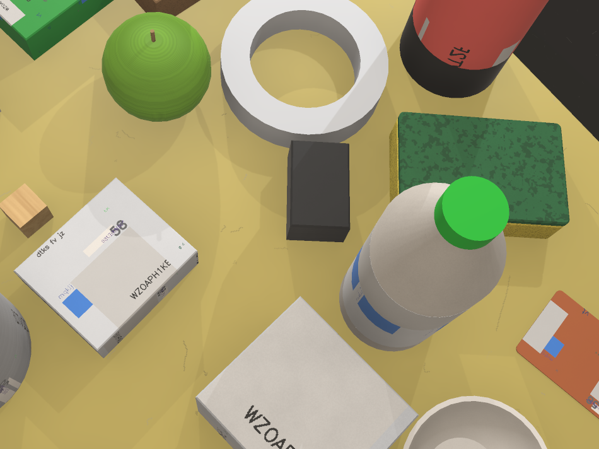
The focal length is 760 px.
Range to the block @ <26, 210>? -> The block @ <26, 210> sits about 46.9 centimeters away.
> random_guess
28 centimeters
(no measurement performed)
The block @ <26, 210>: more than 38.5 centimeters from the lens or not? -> Yep.
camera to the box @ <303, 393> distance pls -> The box @ <303, 393> sits about 39.3 centimeters away.
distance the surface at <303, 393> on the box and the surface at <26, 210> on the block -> 20.9 centimeters or so.
